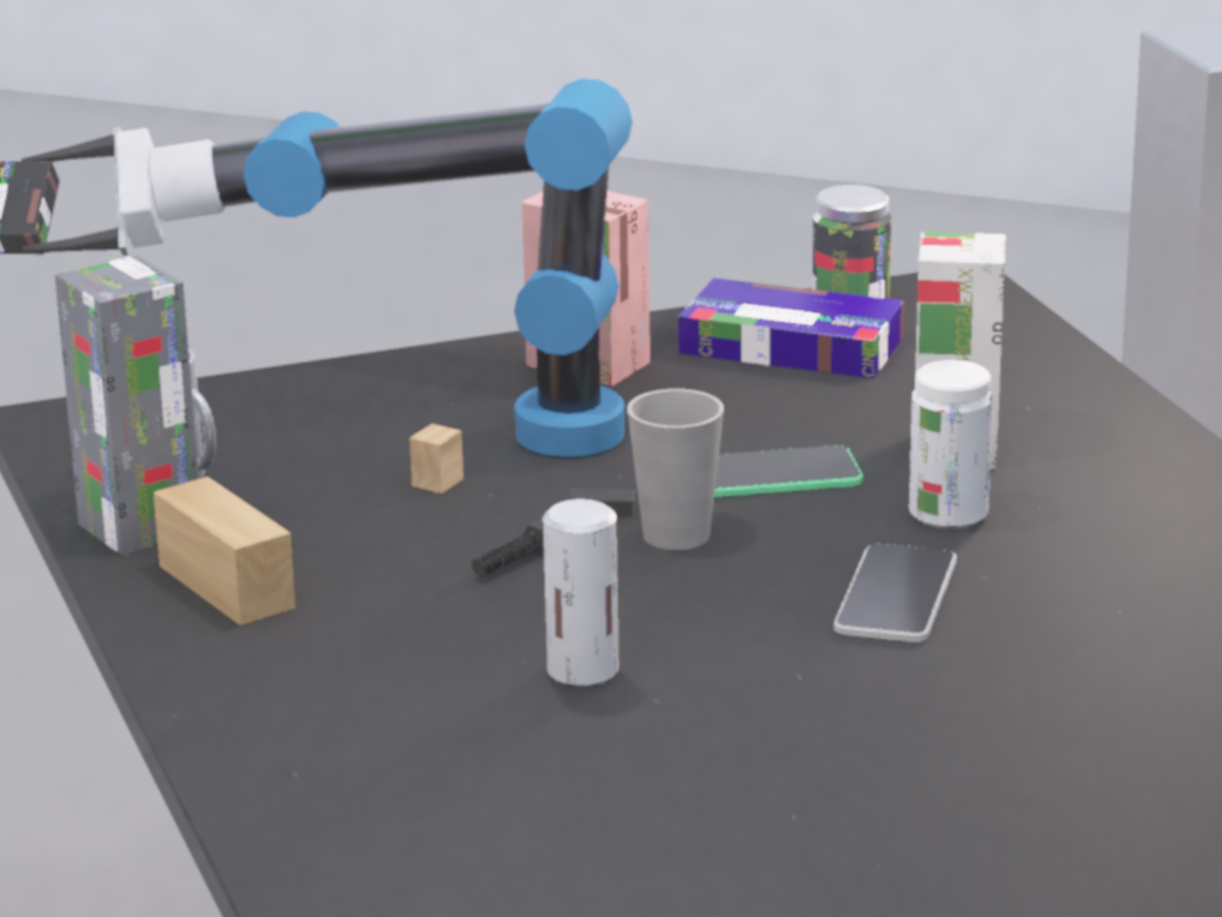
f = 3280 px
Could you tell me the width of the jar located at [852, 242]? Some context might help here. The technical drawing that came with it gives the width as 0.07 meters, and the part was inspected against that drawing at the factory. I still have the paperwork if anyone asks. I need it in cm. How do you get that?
True span ≈ 7.0 cm (your figure)
No estimate is needed, so the answer is 7.0 cm.
